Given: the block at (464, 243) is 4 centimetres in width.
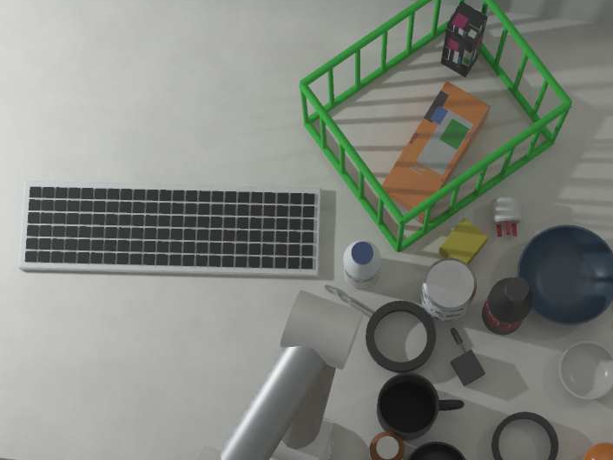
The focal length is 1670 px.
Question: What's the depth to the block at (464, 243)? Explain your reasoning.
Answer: Physical size = 4.0 cm (given)
Edge pixels: (450, 233), (476, 255)
Apparent size = √((476 - 450)² + (255 - 233)²) = 34 px
Distance from the camera = focal length · physical size / apparent size = 1670 · 4.0 / 34 = 196.5 cm
